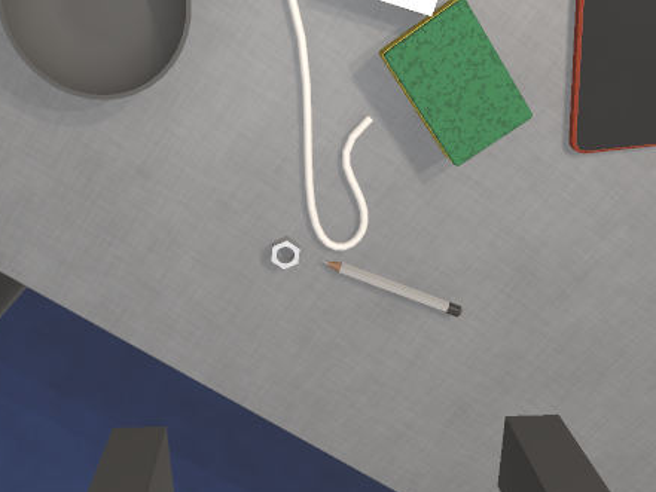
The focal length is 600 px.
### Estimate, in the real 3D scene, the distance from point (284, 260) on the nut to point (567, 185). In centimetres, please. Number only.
20.7

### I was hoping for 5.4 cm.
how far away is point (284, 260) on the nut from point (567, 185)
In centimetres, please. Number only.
20.7

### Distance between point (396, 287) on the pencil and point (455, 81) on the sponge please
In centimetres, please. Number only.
15.4

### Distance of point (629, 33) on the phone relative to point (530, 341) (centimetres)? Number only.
23.2

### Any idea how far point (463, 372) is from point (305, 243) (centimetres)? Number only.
16.8

